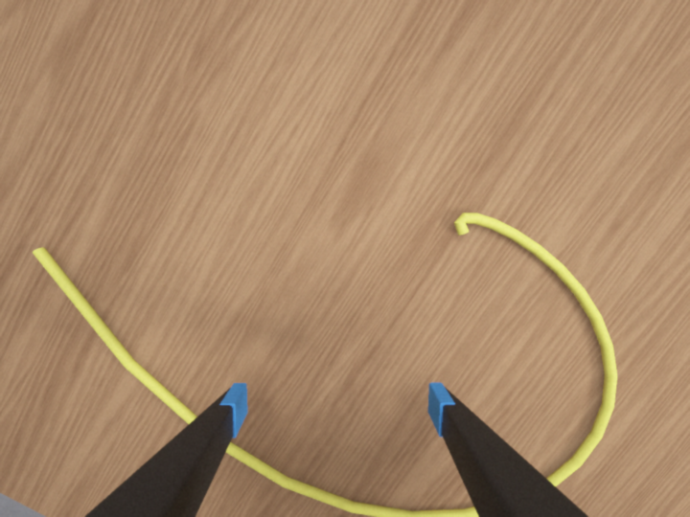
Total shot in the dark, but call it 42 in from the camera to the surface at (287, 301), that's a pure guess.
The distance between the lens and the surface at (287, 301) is 7.7 in.
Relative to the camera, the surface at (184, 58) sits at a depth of 6.9 in.
